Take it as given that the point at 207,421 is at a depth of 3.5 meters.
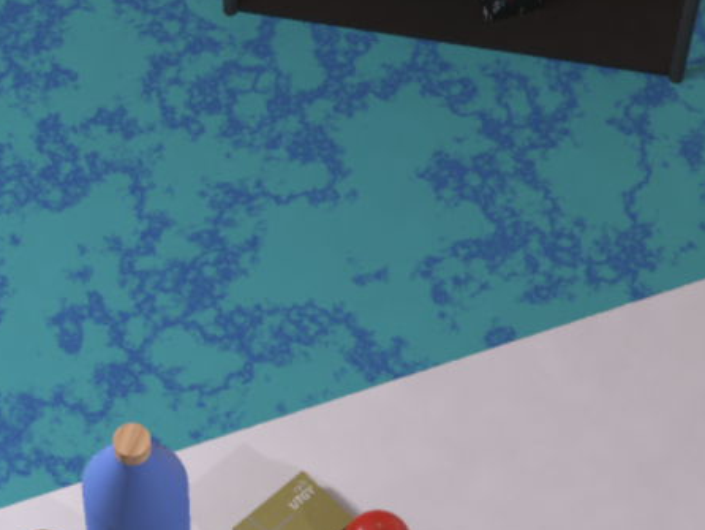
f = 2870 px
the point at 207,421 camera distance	3.5 meters
